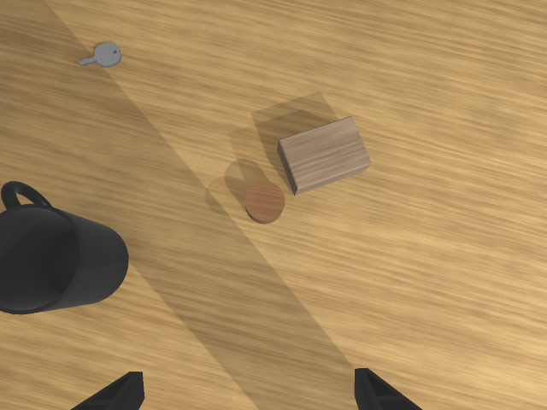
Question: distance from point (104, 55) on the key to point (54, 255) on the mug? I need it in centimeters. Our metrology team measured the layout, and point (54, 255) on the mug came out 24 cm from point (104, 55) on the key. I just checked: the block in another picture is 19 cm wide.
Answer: 24 cm

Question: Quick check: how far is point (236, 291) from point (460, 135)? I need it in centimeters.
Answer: roughly 32.6 cm

